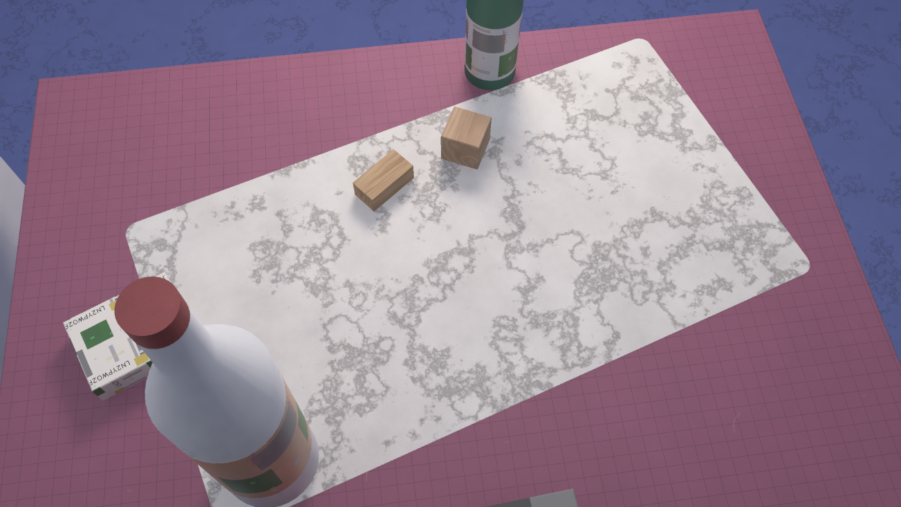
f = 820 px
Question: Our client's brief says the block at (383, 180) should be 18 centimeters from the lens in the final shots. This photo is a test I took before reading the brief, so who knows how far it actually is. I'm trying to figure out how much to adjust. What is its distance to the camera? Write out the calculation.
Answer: Real span ≈ 5.6 cm
Opposite edges: (360, 199), (406, 160)
Span in pixels = √((406 − 360)² + (199 − 160)²) = 60 px
Depth = focal length × real span / span in pixels = 820 × 5.6 / 60 = 76.5 cm
